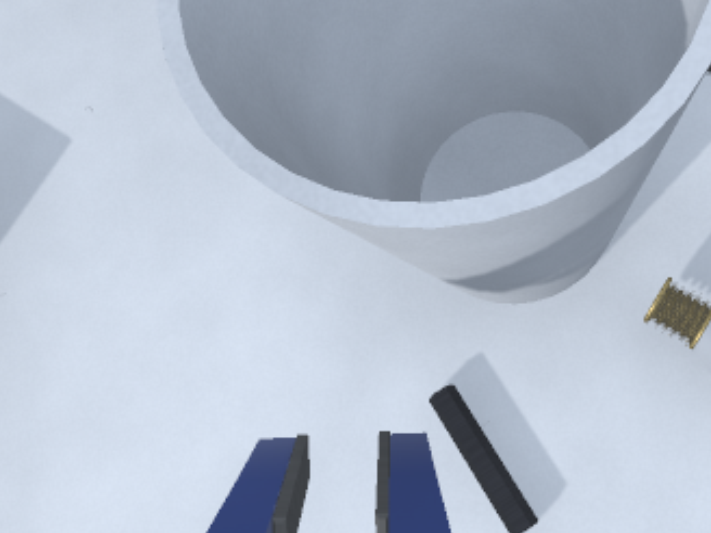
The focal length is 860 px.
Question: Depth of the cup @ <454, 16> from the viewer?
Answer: 17 cm.

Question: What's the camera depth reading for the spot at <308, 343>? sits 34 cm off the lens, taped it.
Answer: 34 cm.

